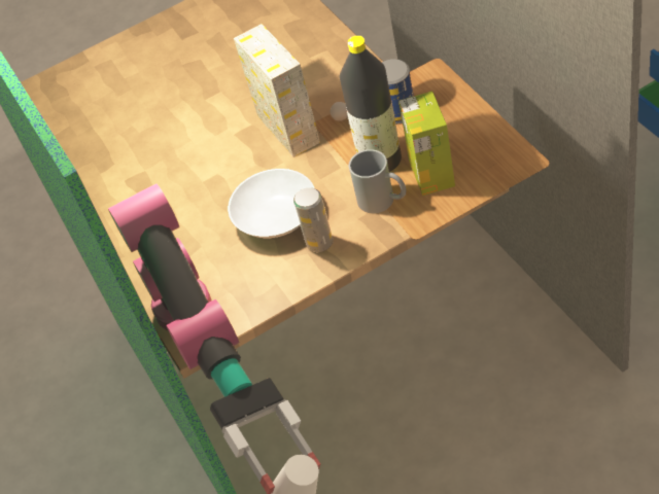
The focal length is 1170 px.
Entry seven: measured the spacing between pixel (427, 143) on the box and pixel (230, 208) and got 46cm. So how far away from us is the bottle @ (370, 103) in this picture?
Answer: Approximately 245cm.
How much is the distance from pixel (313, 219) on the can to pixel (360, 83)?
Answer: Approximately 30cm.
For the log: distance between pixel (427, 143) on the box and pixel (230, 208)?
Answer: 46cm.
